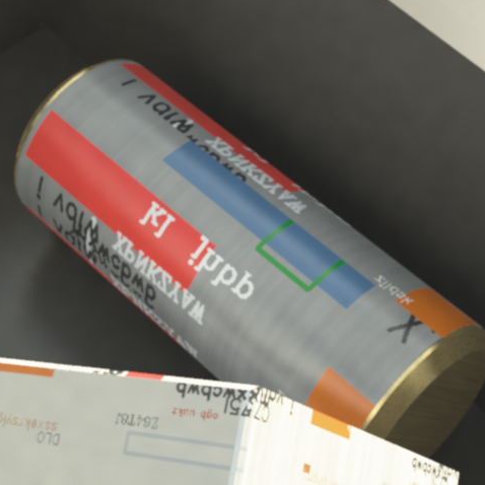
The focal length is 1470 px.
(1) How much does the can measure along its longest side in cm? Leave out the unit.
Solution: 13.9
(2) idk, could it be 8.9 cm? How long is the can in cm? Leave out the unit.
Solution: 13.9
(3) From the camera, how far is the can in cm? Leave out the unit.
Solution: 36.6
